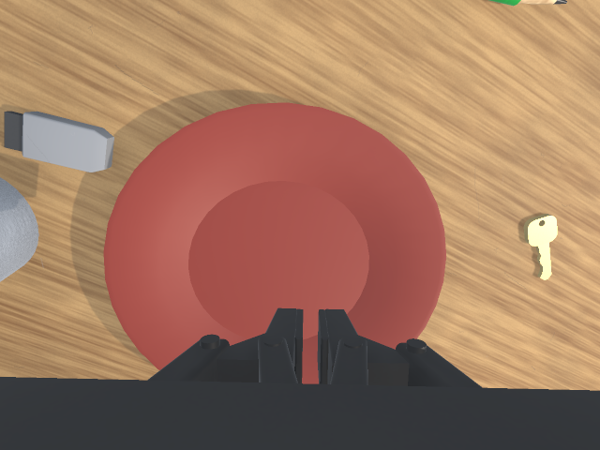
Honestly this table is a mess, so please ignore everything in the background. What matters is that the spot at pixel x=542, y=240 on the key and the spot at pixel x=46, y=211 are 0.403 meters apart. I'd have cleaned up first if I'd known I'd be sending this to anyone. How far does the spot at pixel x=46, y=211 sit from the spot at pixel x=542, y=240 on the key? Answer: 0.403 meters
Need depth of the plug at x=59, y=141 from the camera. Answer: That's 0.239 meters.
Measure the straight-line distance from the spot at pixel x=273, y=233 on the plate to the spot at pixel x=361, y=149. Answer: It comes to 0.095 meters.
